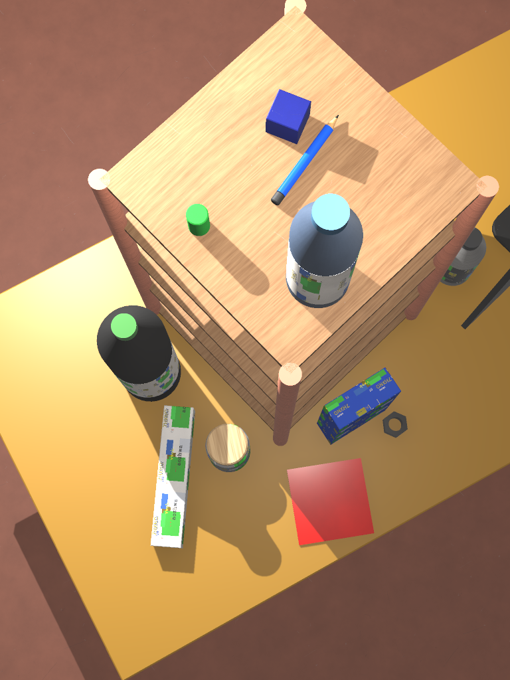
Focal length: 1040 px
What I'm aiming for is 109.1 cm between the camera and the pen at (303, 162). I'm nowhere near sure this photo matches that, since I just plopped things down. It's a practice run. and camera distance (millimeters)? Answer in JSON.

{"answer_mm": 1014}

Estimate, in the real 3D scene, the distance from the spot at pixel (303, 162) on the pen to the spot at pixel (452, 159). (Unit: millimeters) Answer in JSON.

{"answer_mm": 147}

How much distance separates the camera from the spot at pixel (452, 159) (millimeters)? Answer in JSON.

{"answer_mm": 1024}

